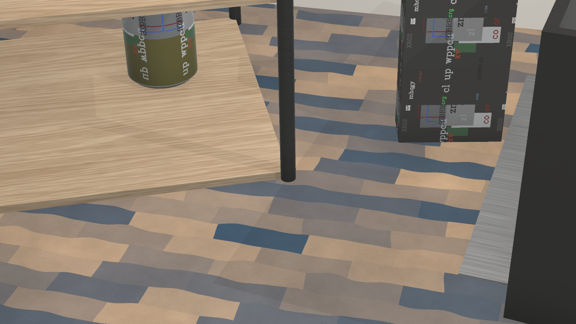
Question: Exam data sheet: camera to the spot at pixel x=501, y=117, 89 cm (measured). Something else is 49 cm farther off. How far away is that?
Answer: 138 cm

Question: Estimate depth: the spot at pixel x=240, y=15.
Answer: 109.2 cm

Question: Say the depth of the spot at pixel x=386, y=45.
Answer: 105.4 cm

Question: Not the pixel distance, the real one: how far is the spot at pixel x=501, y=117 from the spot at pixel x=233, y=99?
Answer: 24.1 cm

